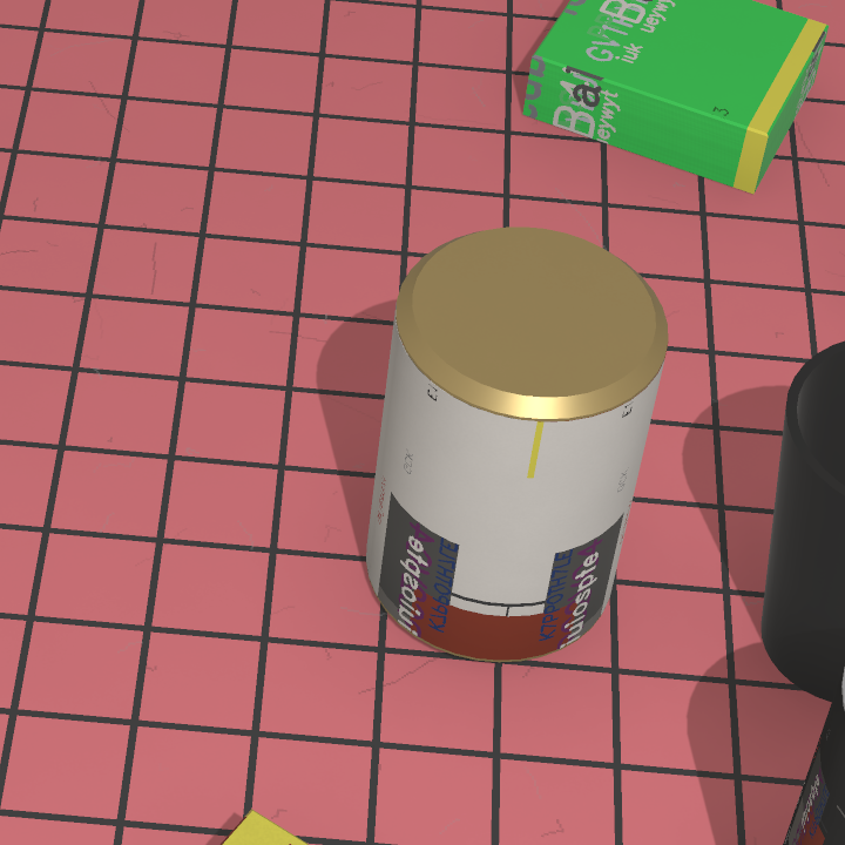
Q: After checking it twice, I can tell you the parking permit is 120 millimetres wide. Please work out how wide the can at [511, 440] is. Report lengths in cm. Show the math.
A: Depth ≈ 70.9 cm
Edge pixels: (382, 418), (639, 470)
Apparent size = √((639 − 382)² + (470 − 418)²) = 262 px
Focal length ≈ 2580 px
Real size = depth × apparent size ÷ focal length = 70.9 × 262 ÷ 2580 = 7.2 cm
